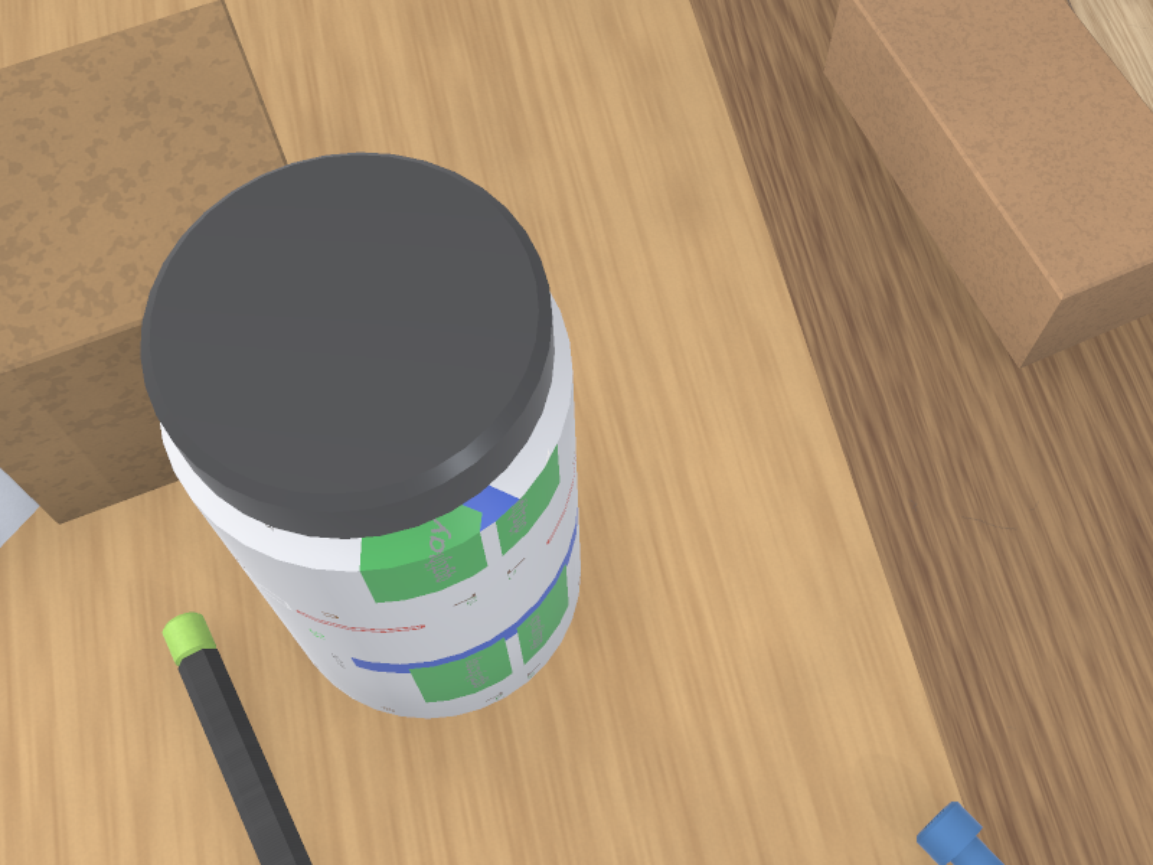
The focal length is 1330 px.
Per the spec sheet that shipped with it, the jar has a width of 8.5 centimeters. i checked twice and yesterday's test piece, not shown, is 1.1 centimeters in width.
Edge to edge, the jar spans 8.5 centimeters.
